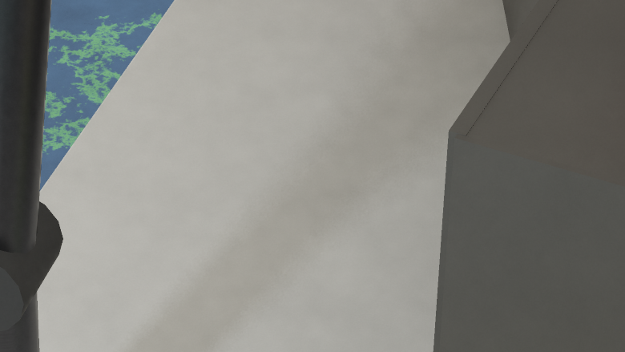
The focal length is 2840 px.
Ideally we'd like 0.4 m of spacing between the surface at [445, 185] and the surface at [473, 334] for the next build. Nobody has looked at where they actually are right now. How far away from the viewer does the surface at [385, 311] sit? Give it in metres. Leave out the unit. 1.75
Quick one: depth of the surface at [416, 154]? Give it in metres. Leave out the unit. 1.88
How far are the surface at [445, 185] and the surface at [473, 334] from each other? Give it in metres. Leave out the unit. 0.09
